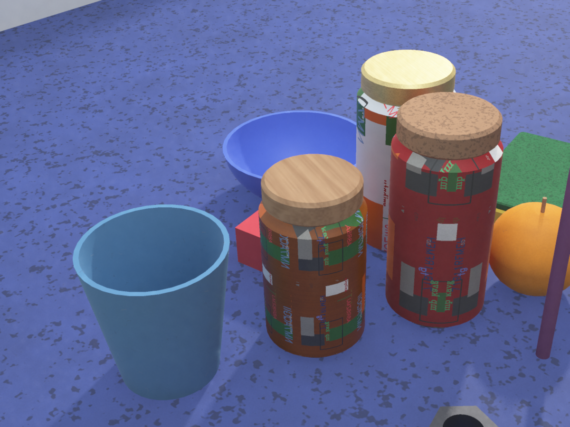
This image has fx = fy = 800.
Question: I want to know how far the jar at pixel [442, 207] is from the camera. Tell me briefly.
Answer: About 0.431 m.

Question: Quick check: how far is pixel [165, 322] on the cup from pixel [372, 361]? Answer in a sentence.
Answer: It comes to 0.131 m.

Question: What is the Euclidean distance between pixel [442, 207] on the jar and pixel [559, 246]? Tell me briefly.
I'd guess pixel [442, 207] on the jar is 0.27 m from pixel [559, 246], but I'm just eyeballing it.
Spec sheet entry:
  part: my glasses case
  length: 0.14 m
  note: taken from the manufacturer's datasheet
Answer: Roughly 0.064 m in a straight line.

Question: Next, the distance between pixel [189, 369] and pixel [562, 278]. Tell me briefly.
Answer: Approximately 0.207 m.

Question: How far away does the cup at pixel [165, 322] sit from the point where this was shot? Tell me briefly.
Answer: About 0.403 m from the camera.

